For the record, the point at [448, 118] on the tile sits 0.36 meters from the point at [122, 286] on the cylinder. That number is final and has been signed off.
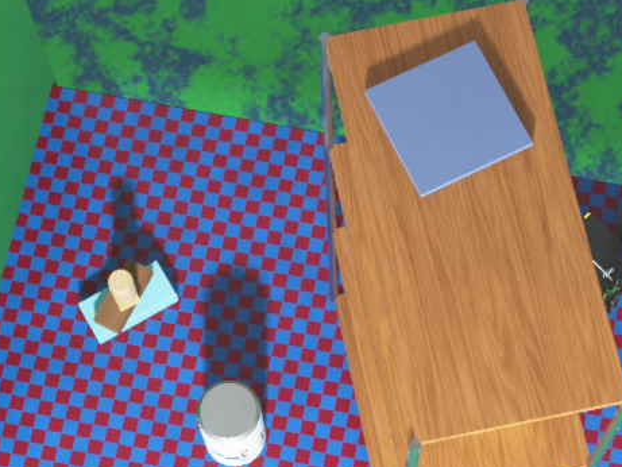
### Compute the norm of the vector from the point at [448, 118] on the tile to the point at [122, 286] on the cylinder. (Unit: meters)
0.36

